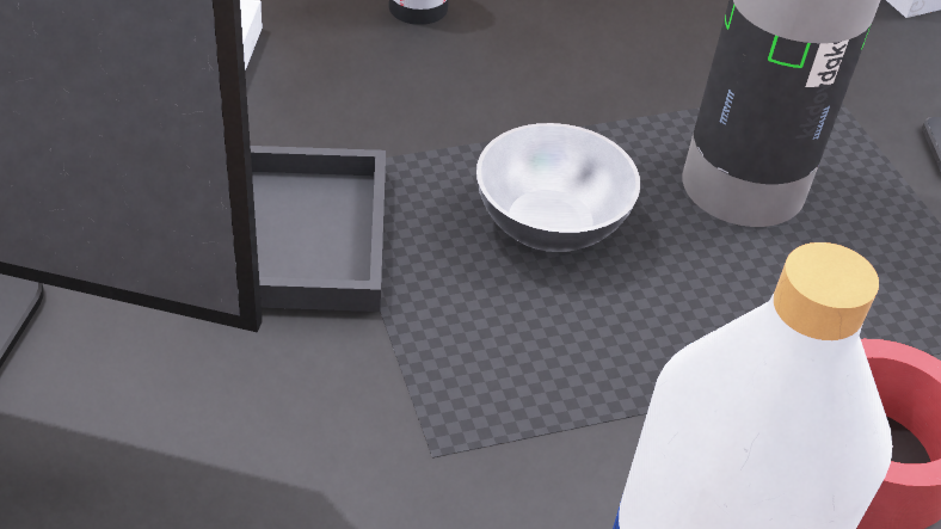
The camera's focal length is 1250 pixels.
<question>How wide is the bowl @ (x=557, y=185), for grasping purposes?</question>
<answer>10.8 centimeters</answer>
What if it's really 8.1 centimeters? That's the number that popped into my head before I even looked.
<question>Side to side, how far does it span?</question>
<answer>10.8 centimeters</answer>
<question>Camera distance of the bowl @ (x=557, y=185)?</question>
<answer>88.9 centimeters</answer>
